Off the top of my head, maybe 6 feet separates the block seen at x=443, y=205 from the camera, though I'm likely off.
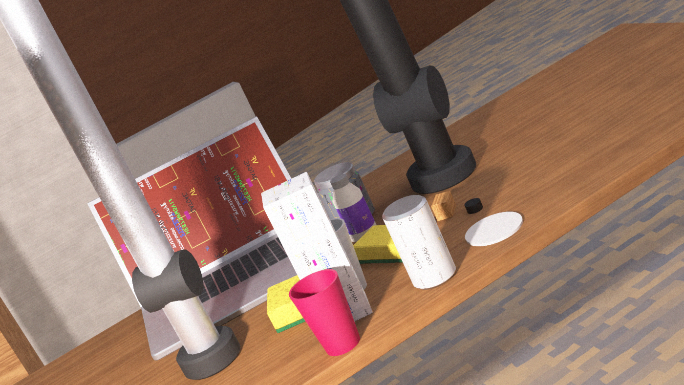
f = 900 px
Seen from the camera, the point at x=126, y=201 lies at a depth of 4 feet.
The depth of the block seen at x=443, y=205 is 5 feet.
